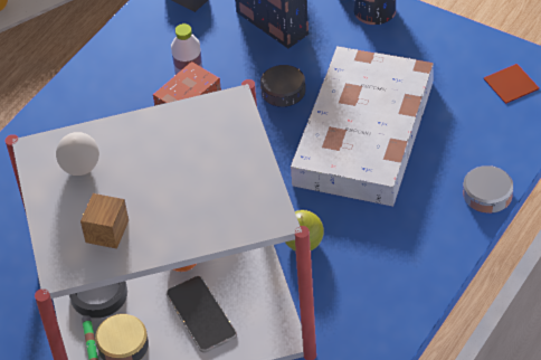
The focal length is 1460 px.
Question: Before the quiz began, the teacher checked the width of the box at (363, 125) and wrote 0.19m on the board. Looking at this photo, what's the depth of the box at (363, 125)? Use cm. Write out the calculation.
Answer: Actual size = 19.0 cm (from the question)
Edges: (313, 108), (414, 140)
Size in pixels = sqrt((414 - 313)^2 + (140 - 108)^2) = 106 px
Distance = focal length * actual size / size in pixels = 1460 * 19.0 / 106 = 261.7 cm
